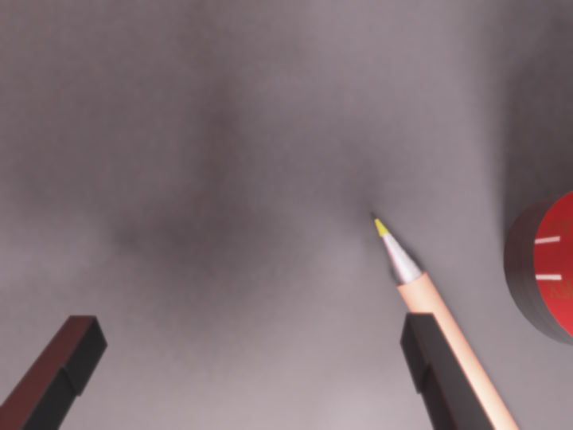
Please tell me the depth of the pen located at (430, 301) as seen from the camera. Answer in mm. 114 millimeters
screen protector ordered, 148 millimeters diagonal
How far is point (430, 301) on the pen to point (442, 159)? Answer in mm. 55 millimeters
